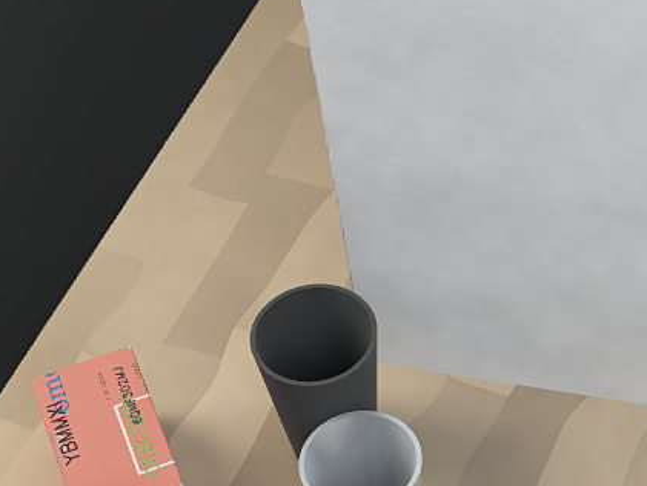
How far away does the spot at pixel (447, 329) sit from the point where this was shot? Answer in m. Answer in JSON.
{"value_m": 1.4}
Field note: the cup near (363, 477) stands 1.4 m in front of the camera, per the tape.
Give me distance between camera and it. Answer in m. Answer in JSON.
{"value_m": 1.4}
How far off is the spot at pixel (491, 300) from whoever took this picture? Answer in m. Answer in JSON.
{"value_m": 1.4}
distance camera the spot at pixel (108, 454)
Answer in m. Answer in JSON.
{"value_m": 1.37}
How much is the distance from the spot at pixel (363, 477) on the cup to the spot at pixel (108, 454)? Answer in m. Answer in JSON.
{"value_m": 0.16}
